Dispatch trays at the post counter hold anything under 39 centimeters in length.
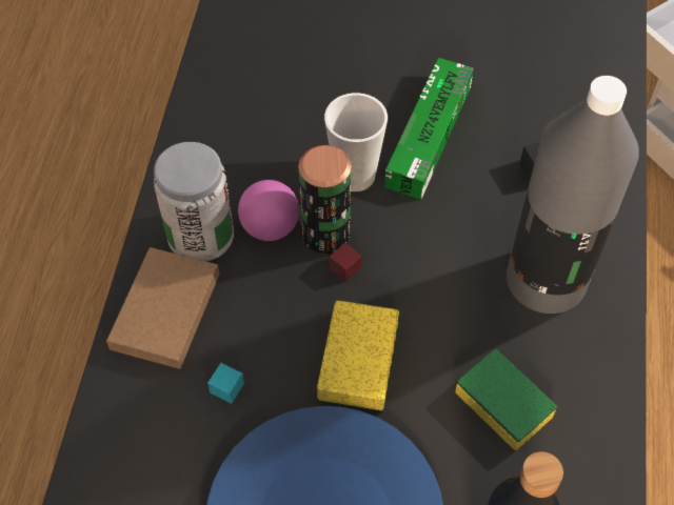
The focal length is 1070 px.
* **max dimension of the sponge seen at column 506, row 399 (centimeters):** 8.8
